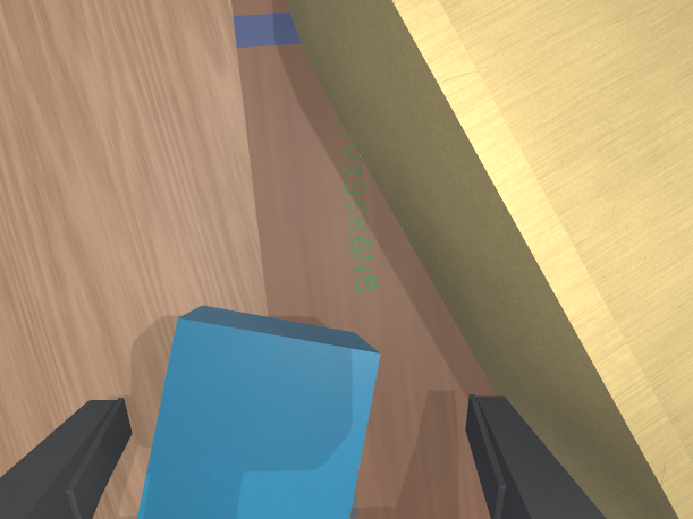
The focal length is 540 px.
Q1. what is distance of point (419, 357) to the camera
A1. ~13 cm.

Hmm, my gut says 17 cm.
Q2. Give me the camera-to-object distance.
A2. ~13 cm.

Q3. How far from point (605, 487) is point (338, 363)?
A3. ~5 cm.

